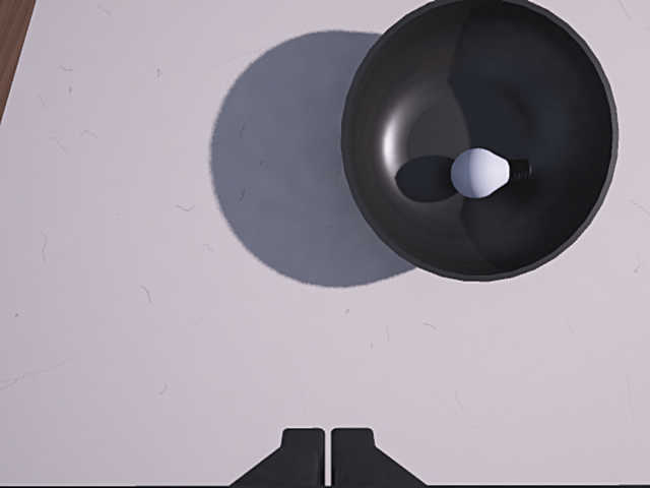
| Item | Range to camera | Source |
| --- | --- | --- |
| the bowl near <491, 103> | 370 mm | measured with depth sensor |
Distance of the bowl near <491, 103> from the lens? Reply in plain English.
It's 370 mm away.

